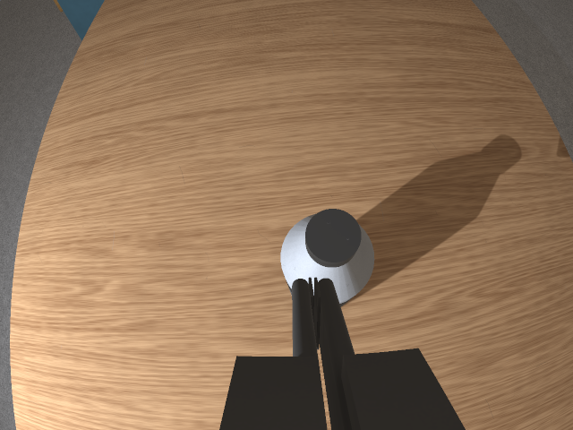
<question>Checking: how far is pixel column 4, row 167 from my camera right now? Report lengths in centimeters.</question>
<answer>133.8 cm.</answer>
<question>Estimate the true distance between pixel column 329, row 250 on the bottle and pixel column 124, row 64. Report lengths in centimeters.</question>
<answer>50.8 cm.</answer>
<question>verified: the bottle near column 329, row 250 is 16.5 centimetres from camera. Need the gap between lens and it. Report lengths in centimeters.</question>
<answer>16.5 cm.</answer>
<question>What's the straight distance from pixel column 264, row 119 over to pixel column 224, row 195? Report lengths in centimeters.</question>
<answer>11.3 cm.</answer>
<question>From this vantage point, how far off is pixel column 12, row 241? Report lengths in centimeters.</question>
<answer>116.1 cm.</answer>
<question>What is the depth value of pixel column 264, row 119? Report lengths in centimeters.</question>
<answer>39.1 cm.</answer>
